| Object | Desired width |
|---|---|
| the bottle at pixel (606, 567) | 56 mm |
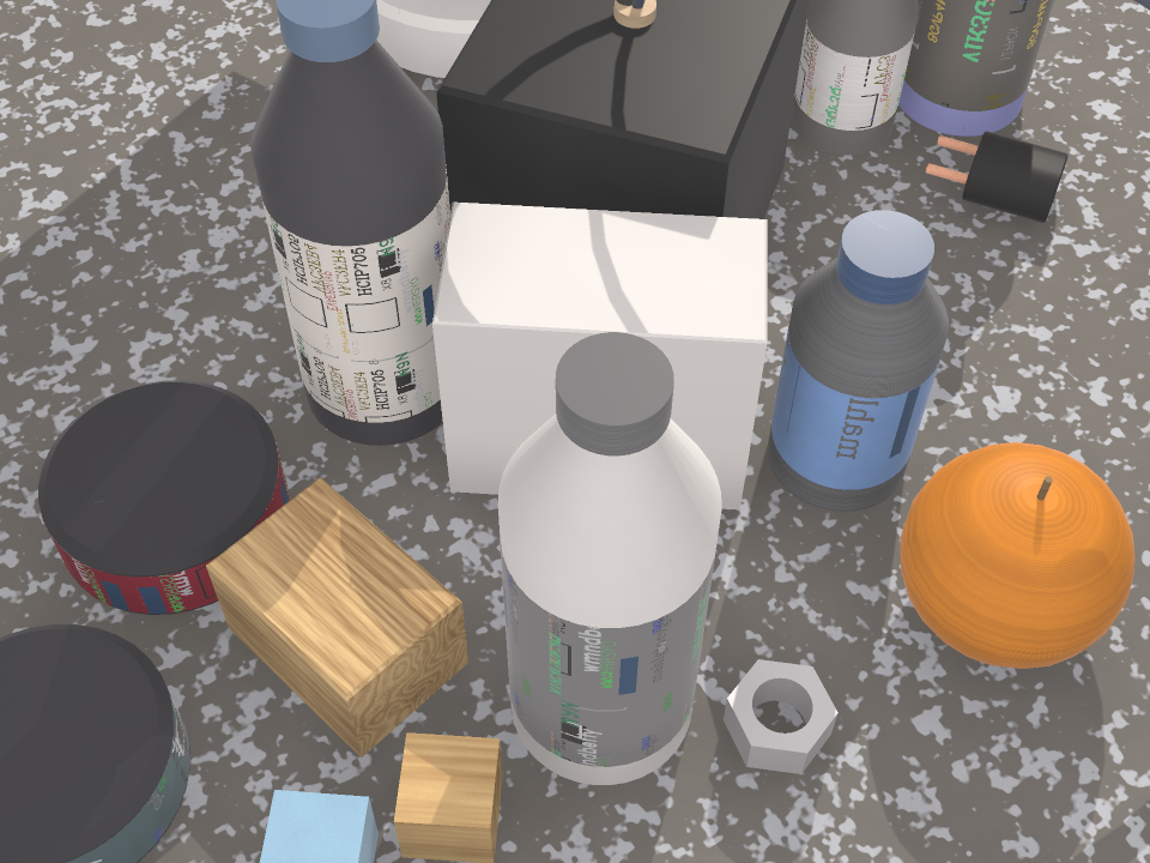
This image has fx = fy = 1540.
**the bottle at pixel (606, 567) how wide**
About 60 mm.

